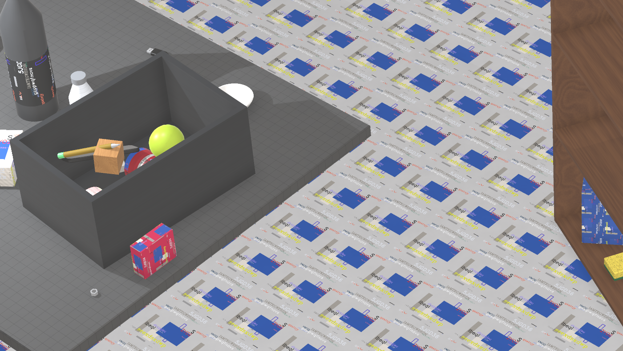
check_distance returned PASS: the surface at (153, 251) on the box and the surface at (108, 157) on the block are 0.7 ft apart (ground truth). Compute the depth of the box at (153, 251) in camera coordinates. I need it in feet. 15.2 ft.
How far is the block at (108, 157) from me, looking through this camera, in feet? 15.4 ft.
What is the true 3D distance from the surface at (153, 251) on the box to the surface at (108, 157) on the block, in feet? 0.7 ft.
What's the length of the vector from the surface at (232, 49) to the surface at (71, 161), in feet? 6.1 ft.
